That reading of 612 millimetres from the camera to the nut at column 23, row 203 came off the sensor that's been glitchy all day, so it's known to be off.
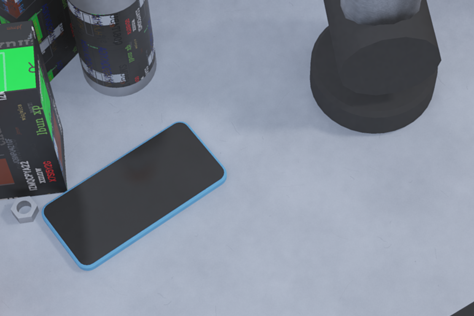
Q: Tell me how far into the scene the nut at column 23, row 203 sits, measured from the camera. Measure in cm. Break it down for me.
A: True span ≈ 2.0 cm
Opposite edges: (15, 217), (34, 202)
Span in the image = √((34 − 15)² + (217 − 202)²) = 24 px
Focal length ≈ 1310 px
Distance from the camera = focal length × true span ÷ span in the image = 1310 × 2.0 ÷ 24 = 109.2 cm
